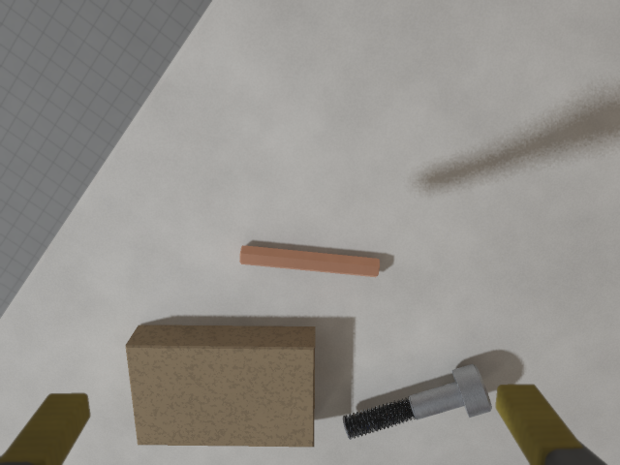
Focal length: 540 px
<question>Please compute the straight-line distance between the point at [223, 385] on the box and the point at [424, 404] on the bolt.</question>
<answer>Approximately 9.5 centimeters.</answer>
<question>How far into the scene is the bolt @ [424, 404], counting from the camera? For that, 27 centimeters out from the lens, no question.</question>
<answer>27 centimeters.</answer>
